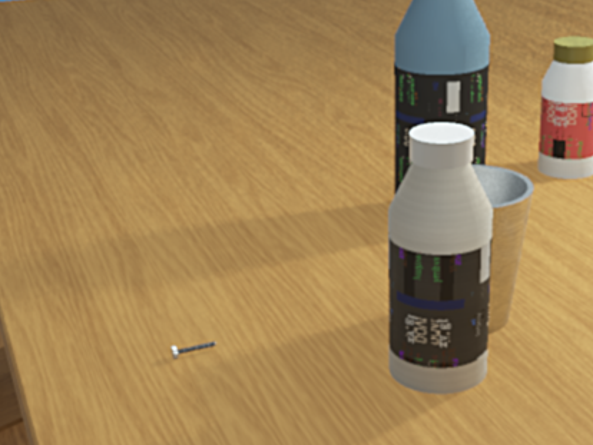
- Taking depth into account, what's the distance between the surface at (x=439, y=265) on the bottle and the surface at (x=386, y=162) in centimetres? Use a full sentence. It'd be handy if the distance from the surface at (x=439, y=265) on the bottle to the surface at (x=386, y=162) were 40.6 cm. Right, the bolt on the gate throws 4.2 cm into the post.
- A string stretched from the surface at (x=439, y=265) on the bottle to the surface at (x=386, y=162) would measure 35.4 centimeters.
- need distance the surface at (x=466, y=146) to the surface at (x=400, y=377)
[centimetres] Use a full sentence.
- A string stretched from the surface at (x=466, y=146) to the surface at (x=400, y=377) would measure 12.6 centimeters.
